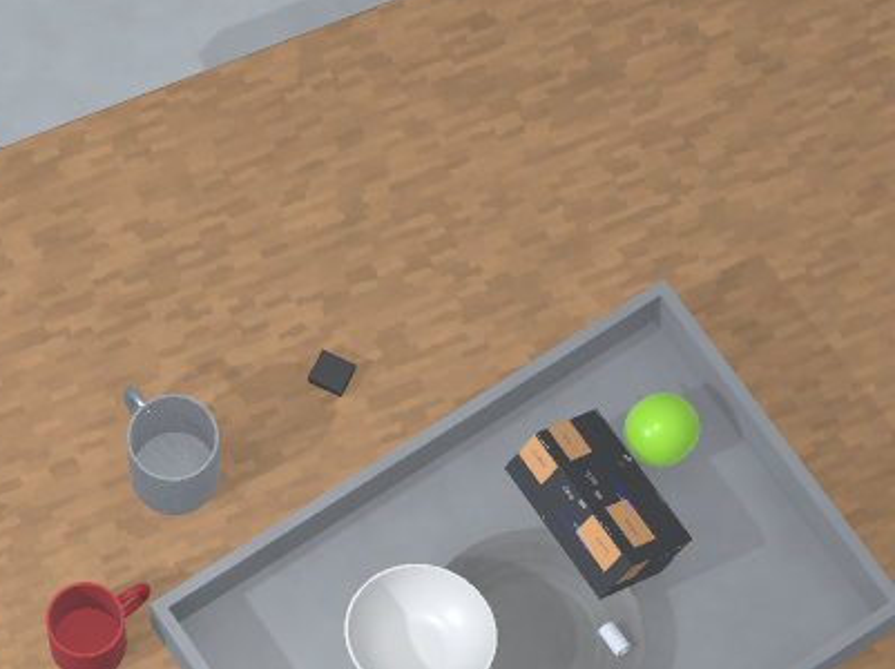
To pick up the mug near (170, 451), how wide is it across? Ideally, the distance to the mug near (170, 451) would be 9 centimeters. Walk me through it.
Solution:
Distance ≈ 411.3 cm
Edge pixels: (128, 450), (217, 450)
Size in the image = 217 − 128 = 89 px
Focal length ≈ 4190 px
Physical size = distance × size in the image ÷ focal length = 411.3 × 89 ÷ 4190 = 8.7 cm
